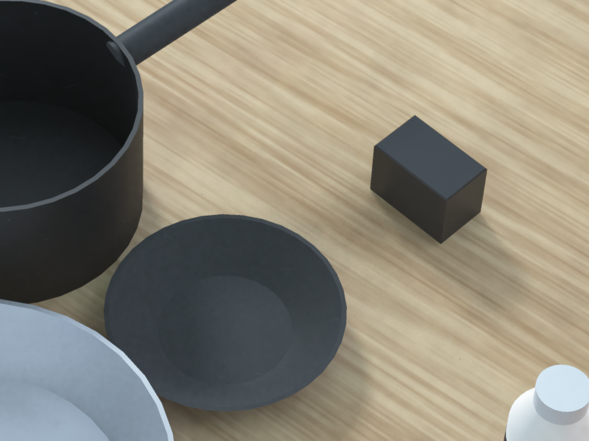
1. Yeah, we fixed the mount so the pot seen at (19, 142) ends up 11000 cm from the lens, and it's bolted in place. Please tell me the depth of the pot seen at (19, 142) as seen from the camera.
I think there's been a mix-up: it looks like 139.8 cm, not 11000 cm.
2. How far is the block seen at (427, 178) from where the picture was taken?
133.7 cm
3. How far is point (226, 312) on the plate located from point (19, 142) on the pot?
18.8 cm
